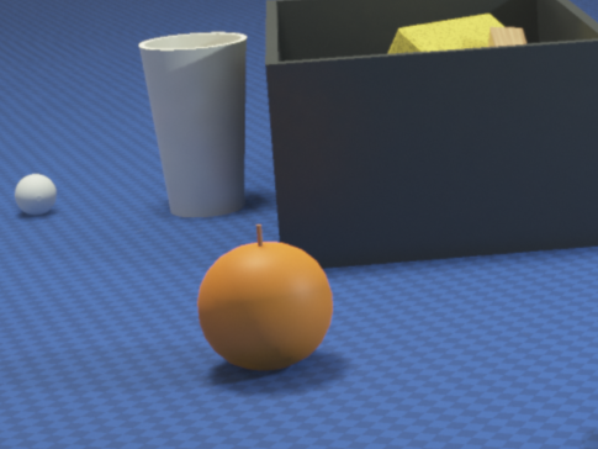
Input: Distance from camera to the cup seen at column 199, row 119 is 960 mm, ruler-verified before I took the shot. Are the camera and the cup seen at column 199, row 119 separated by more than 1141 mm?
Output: no
